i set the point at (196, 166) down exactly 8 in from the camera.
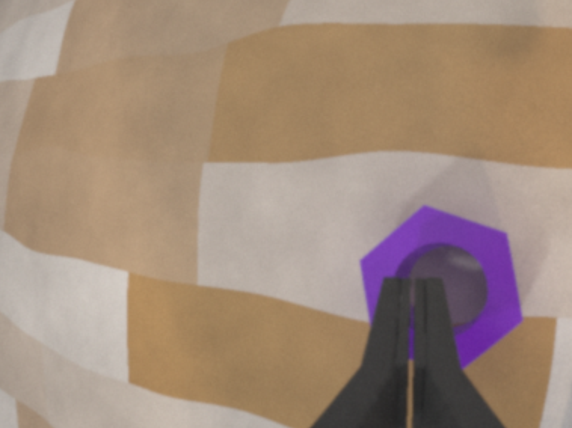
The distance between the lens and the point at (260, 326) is 7.1 in.
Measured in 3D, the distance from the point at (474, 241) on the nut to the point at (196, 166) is 5.1 in.
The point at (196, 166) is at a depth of 8 in.
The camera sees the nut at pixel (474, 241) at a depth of 4.8 in.
